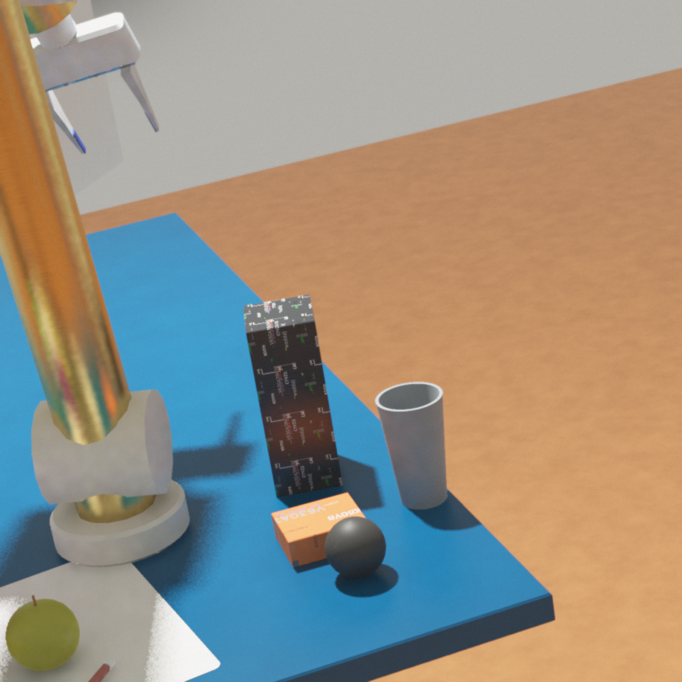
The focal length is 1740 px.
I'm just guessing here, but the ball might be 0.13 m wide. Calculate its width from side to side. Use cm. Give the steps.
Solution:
Distance ≈ 158.9 cm
Edge pixels: (324, 547), (385, 547)
Span in the image = 385 - 324 = 61 px
Physical span = distance * span in the image / focal length = 158.9 * 61 / 1740 = 5.6 cm
